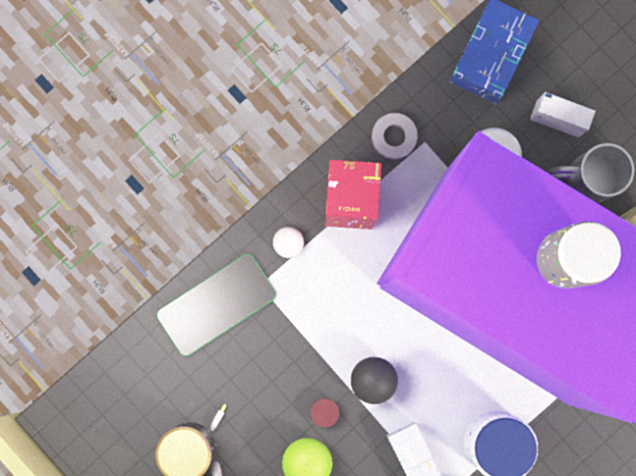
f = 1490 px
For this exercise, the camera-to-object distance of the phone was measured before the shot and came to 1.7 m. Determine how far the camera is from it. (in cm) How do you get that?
Distance: about 170.0 cm (from the question)
There's nothing to calculate: the depth is 170.0 cm.
